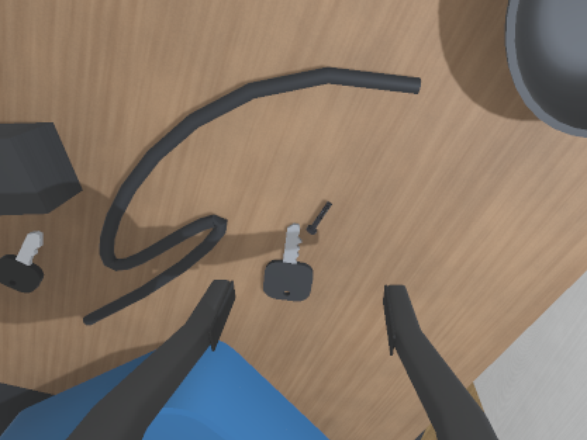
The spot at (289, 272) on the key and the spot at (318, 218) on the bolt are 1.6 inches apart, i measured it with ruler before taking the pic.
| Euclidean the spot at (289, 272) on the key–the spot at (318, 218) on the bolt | 1.6 inches |
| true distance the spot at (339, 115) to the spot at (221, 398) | 7 inches |
